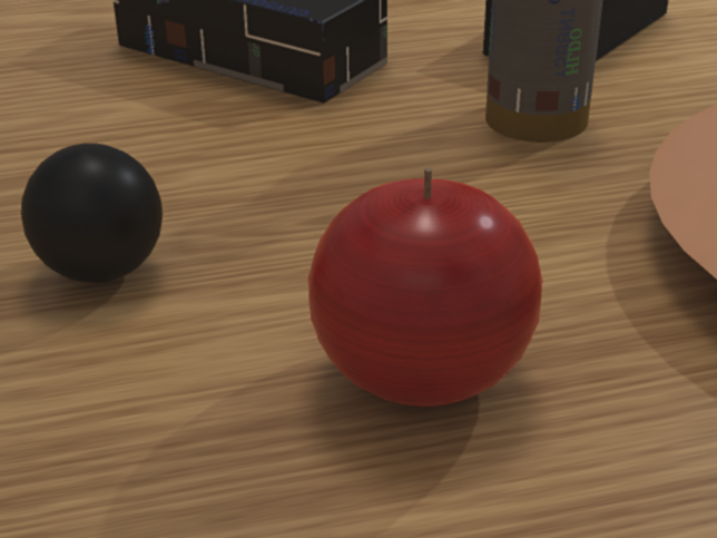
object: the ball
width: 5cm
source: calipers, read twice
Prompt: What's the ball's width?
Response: 5cm, as you mentioned.

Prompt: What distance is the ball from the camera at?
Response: That's 42cm.

